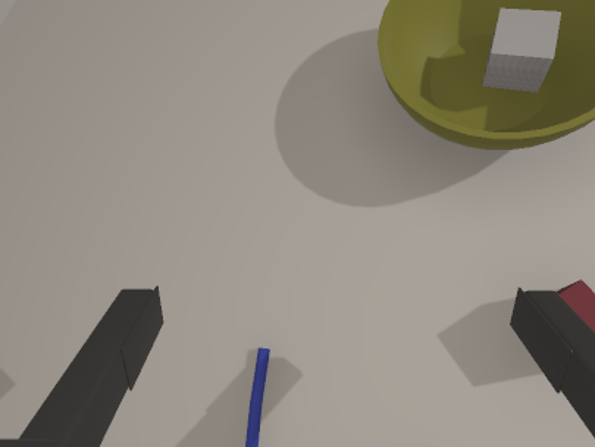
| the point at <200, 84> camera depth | 26.5 cm |
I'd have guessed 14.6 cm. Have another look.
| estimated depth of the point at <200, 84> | 26.5 cm |
